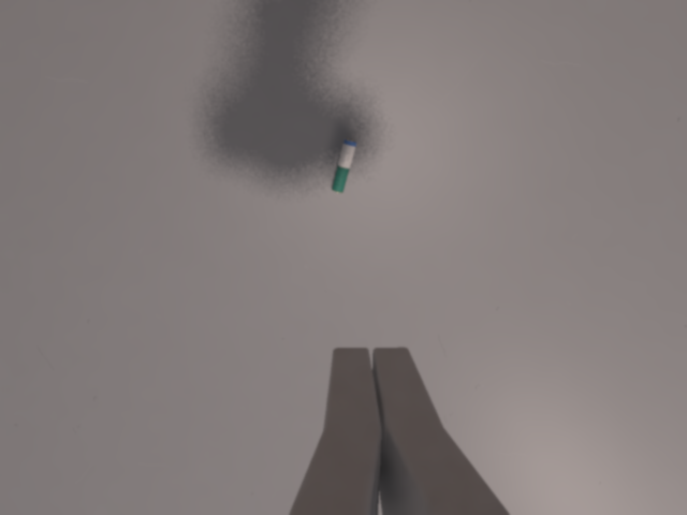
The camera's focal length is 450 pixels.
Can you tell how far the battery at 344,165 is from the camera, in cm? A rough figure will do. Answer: 37 centimetres.
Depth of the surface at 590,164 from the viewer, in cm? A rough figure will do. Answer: 38 centimetres.
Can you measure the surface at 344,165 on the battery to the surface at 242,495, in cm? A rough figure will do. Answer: 39 centimetres.
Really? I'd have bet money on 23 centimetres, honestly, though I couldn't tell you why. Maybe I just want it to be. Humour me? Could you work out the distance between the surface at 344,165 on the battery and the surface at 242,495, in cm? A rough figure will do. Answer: 39 centimetres.
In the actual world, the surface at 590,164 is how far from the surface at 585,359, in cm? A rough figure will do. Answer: 20 centimetres.
